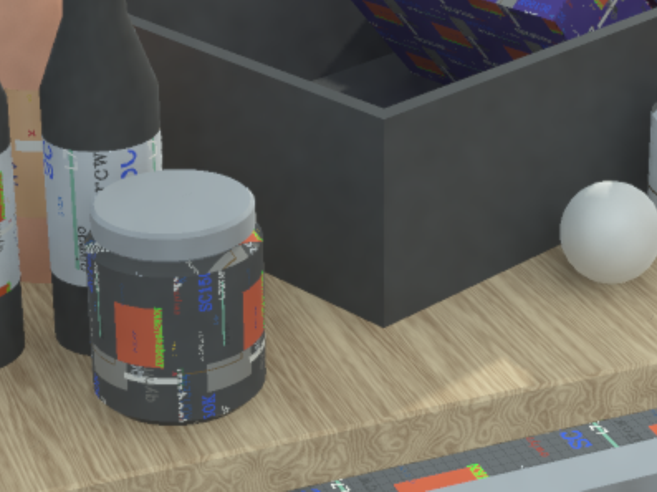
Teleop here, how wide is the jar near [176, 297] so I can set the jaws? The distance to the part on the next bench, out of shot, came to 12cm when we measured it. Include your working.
Depth: about 96.6 cm
Edge pixels: (88, 300), (263, 294)
Size in the image = sqrt((263 - 88)^2 + (300 - 294)^2) = 175 px
Focal length: about 2000 px
Actual size = depth * size in the image / focal length = 96.6 * 175 / 2000 = 8.5 cm
